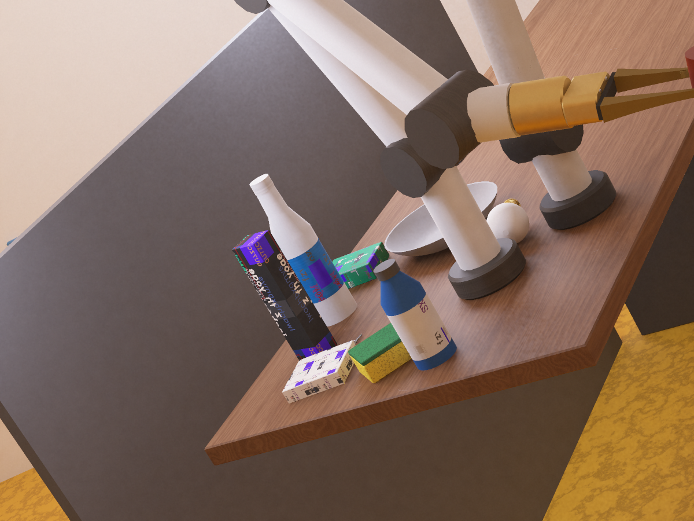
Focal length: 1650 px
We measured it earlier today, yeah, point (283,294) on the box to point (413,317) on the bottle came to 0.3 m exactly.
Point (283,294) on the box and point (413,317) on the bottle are 0.3 m apart.
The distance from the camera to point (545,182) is 2.5 m.
